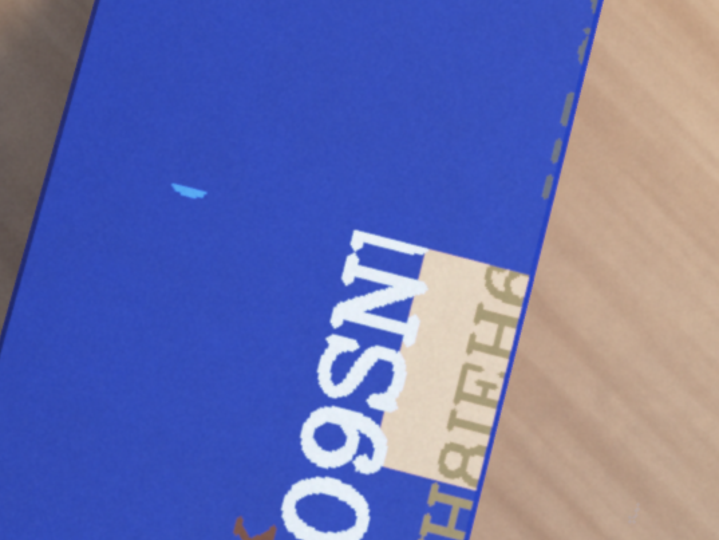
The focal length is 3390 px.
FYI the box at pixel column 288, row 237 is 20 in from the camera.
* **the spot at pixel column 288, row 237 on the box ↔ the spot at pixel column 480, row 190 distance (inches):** 1
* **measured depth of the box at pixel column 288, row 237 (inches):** 20
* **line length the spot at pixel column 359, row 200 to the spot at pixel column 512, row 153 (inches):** 1
